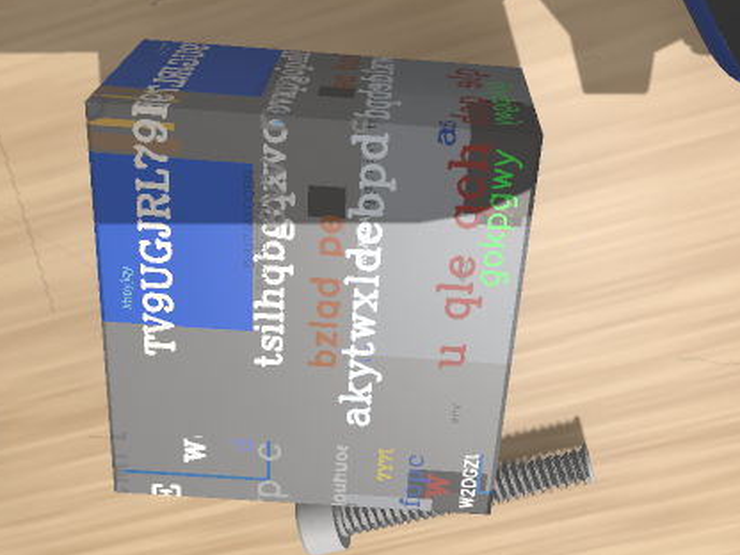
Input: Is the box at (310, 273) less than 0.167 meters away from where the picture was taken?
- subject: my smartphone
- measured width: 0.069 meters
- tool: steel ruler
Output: yes
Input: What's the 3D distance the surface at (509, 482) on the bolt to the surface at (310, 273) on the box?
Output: around 0.068 meters
